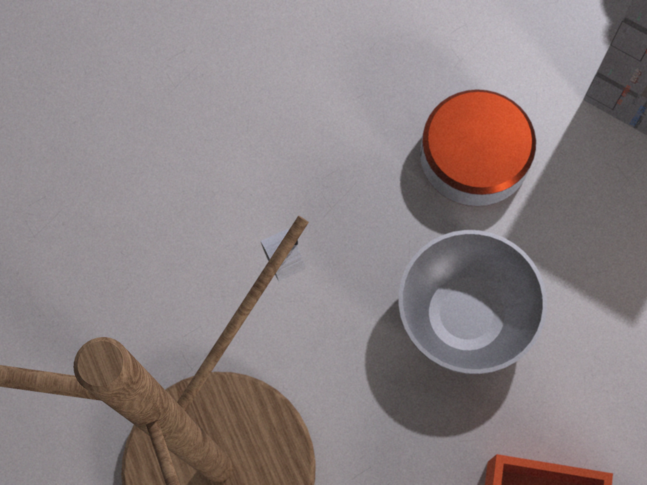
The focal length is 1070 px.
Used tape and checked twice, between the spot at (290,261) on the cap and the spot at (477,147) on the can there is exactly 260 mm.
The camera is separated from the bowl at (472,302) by 698 mm.
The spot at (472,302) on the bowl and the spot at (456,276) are 20 mm apart.
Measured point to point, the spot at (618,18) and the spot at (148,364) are 406 mm apart.
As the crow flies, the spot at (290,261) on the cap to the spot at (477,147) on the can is 260 mm.
